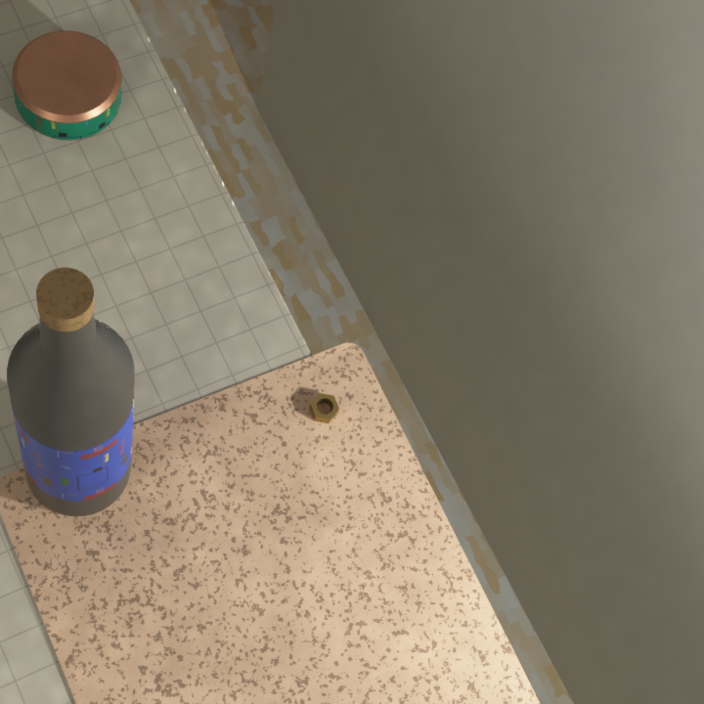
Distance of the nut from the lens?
Roughly 41.4 in from the viewpoint.
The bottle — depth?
That's 31.8 in.
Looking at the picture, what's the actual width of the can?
roughly 3.3 in
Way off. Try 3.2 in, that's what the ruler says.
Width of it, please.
3.2 in wide.
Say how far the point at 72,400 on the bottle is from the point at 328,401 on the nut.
Straight line: 11 in.
